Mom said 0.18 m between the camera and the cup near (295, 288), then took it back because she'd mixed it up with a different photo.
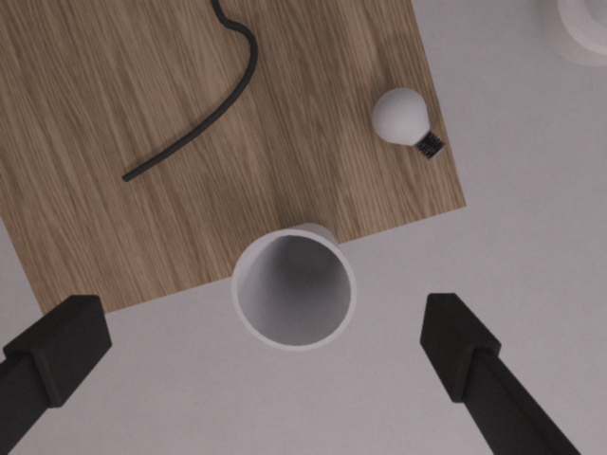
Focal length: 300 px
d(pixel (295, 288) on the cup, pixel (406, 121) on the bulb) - 0.143 m
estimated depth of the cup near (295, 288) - 0.226 m
